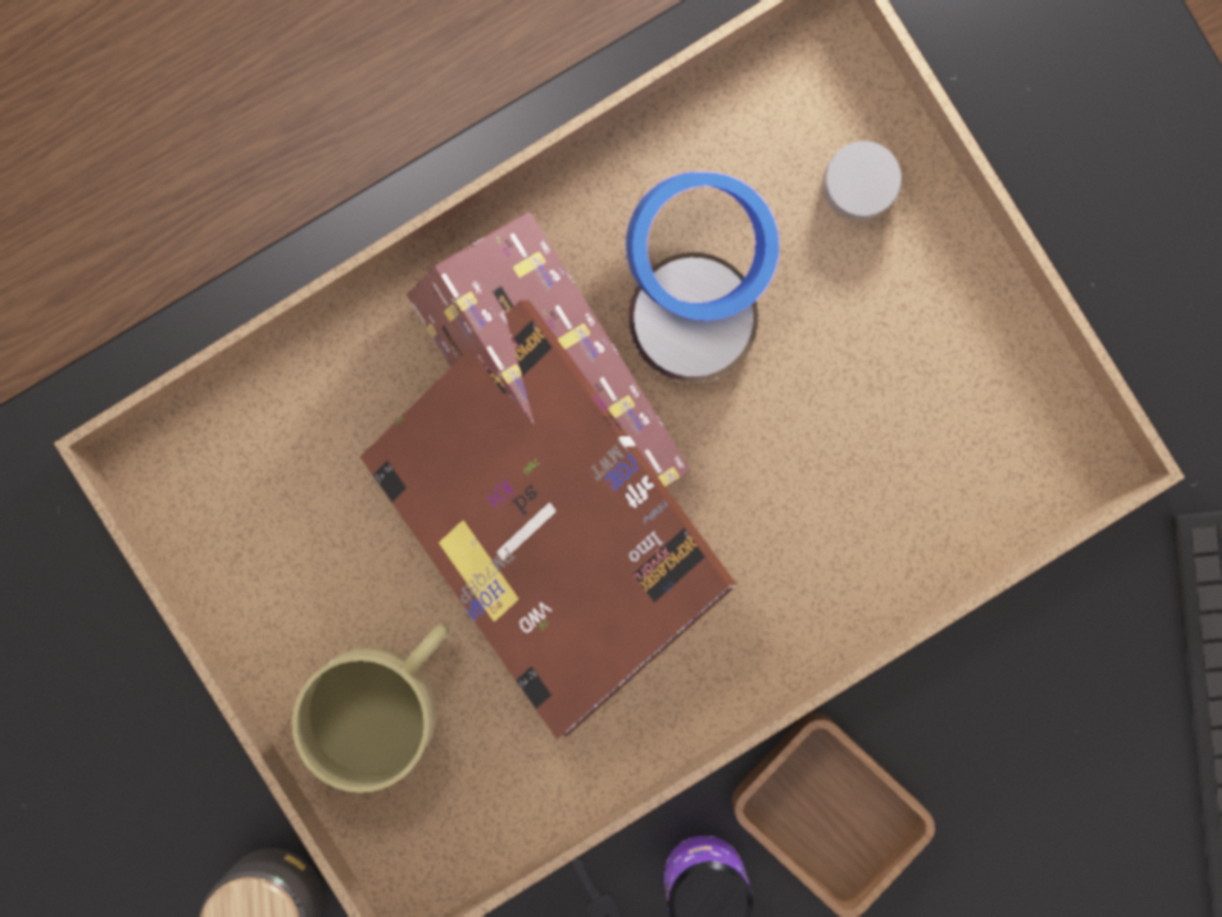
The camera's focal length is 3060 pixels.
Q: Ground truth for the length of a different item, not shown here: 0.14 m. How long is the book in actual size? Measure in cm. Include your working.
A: Depth ~ 192.8 cm
Endpoints: (440, 379), (648, 664)
Apparent size = sqrt((648 - 440)**2 + (664 - 379)**2) = 353 px
Actual size = depth * apparent size / focal length = 192.8 * 353 / 3060 = 22.2 cm
